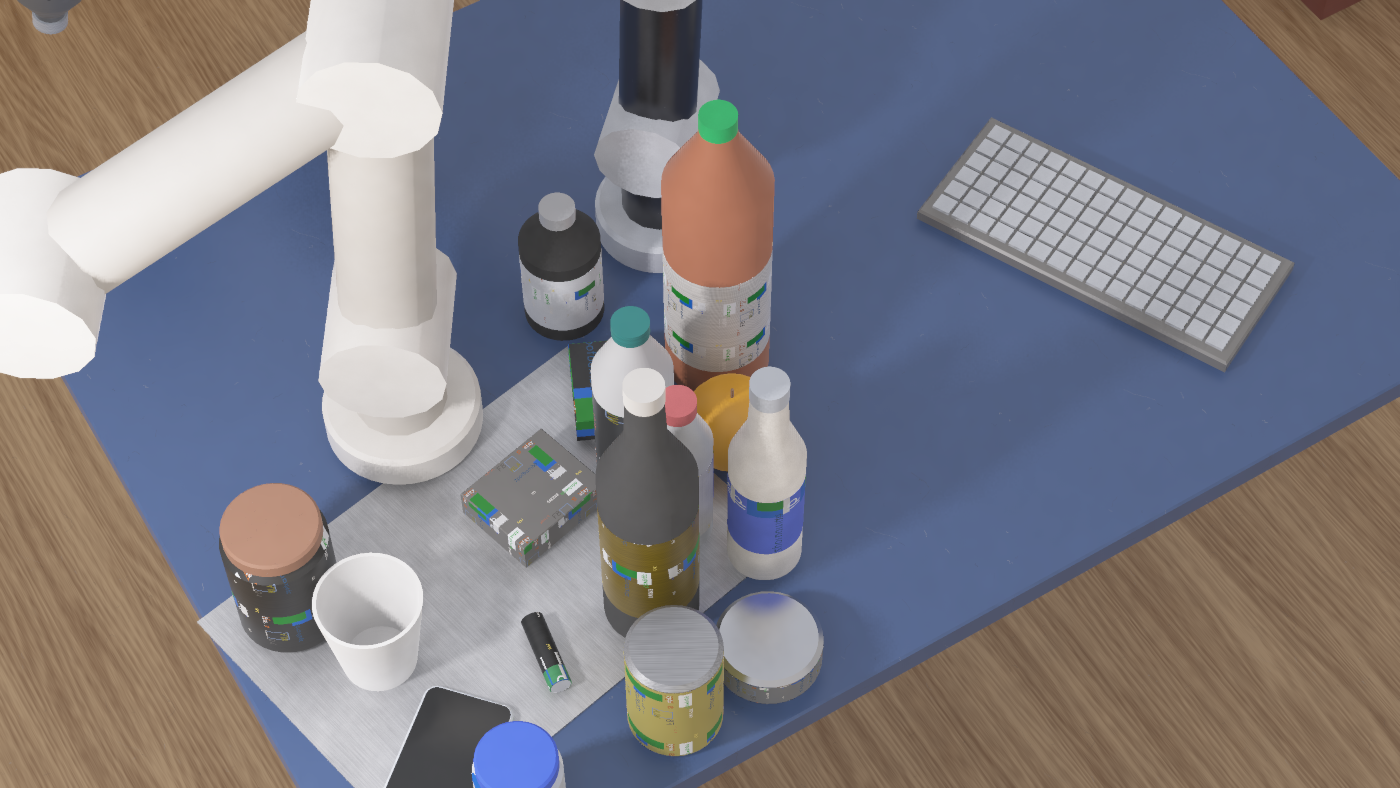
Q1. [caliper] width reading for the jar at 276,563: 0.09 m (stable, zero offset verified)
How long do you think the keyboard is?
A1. 0.34 m

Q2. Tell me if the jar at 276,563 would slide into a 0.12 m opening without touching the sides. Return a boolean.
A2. true

